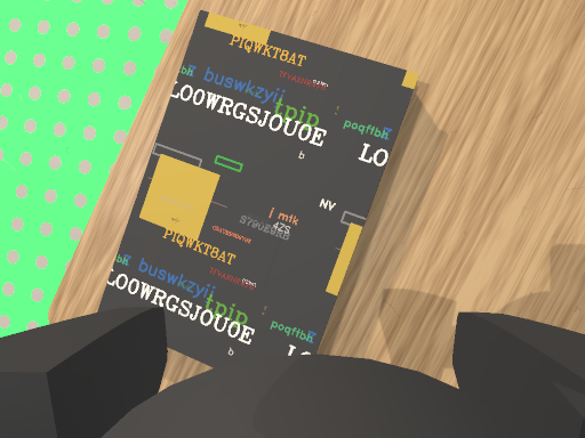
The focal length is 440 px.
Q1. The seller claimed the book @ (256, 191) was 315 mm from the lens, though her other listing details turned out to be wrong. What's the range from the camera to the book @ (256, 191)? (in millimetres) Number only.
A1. 228

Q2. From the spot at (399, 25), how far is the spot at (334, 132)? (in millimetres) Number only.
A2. 70

